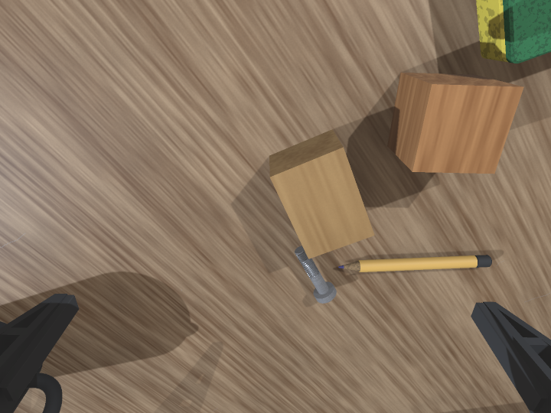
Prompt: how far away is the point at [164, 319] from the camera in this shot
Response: The distance from the camera to the point at [164, 319] is 0.263 meters.

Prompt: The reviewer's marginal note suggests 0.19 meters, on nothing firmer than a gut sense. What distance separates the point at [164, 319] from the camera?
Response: The z-distance from the camera to the point at [164, 319] is 0.263 meters.

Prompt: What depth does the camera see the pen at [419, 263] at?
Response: The distance from the camera to the pen at [419, 263] is 0.235 meters.

